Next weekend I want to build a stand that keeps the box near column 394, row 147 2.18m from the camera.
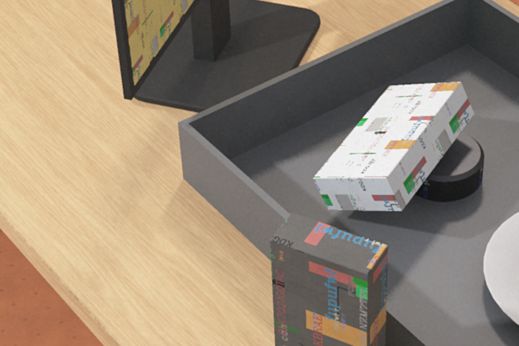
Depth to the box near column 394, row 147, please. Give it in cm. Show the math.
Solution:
Real size ≈ 17.3 cm
Endpoints: (344, 209), (450, 82)
Size in pixels = sqrt((450 - 344)^2 + (209 - 82)^2) = 165 px
Focal length ≈ 1400 px
Distance = focal length * real size / size in pixels = 1400 * 17.3 / 165 = 146.8 cm
